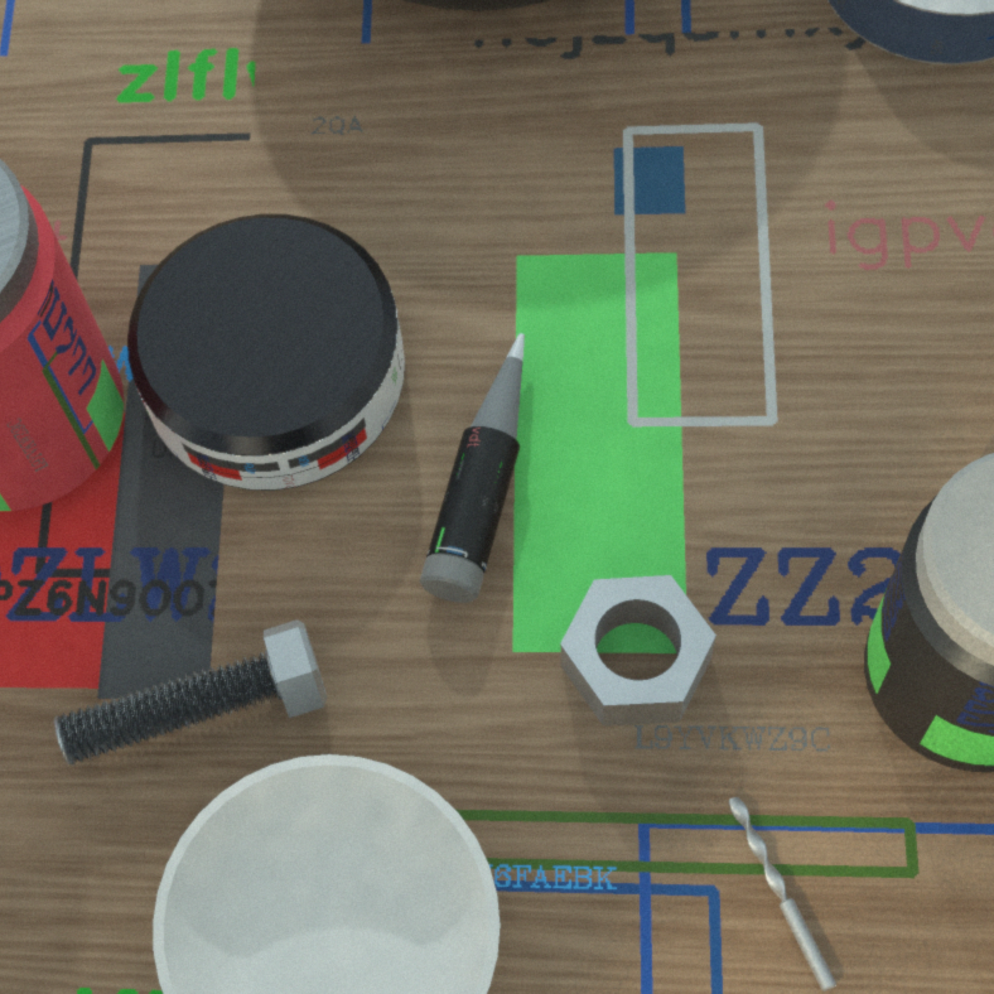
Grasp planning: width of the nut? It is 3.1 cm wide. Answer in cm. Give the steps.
Physical size = 3.1 cm, as given
There's nothing to calculate: the width is 3.1 cm.
